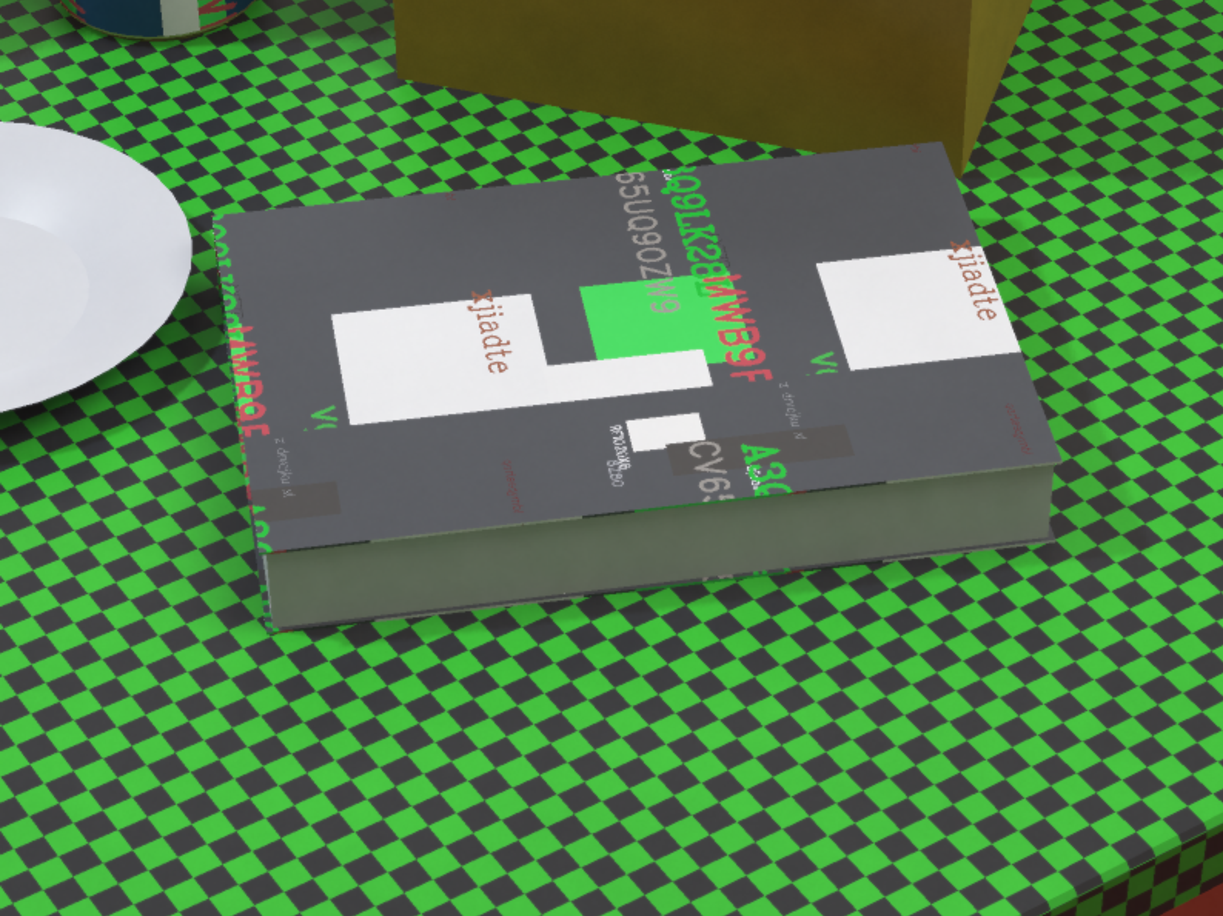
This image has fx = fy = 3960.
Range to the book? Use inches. 46.9 inches
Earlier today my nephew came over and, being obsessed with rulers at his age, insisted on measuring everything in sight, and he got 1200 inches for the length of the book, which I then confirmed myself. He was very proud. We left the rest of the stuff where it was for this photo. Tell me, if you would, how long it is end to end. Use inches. 1200 inches can't be right. It looks like about 9.3 inches.
